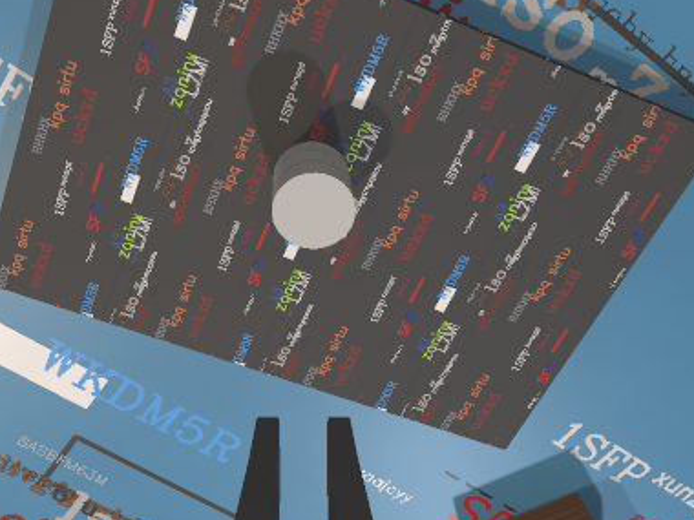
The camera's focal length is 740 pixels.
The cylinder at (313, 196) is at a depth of 226 mm.
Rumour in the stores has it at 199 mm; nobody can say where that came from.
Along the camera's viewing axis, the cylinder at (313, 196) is 226 mm out.
